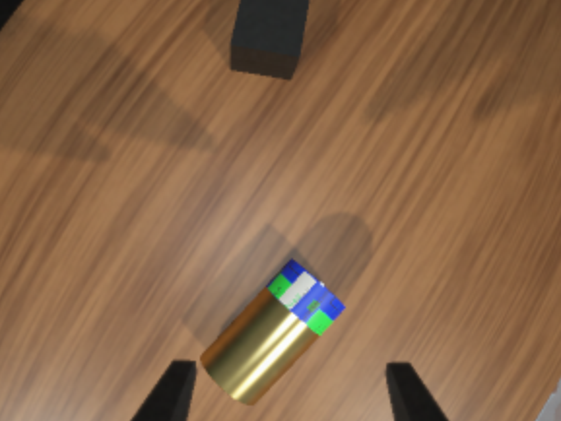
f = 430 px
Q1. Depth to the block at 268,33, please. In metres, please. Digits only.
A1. 0.178

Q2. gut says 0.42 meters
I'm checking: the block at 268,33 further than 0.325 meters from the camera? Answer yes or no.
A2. no

